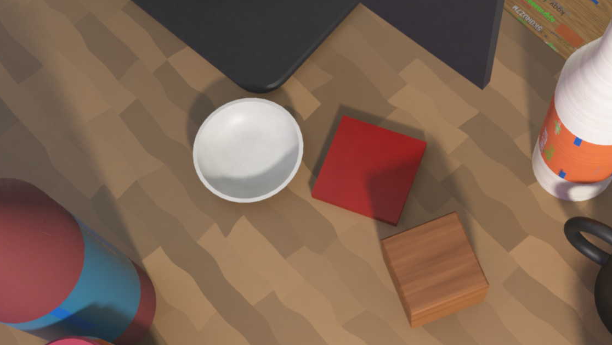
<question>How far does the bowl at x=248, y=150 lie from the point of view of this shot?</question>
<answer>Roughly 683mm</answer>
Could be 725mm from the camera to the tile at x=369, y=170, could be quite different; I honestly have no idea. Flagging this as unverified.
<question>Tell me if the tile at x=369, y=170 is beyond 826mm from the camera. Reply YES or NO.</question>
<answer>NO</answer>
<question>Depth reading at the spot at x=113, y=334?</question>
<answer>Roughly 599mm</answer>
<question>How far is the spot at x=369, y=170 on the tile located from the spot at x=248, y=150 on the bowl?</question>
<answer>Roughly 97mm</answer>
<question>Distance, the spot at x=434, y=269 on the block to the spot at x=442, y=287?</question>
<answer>Roughly 13mm</answer>
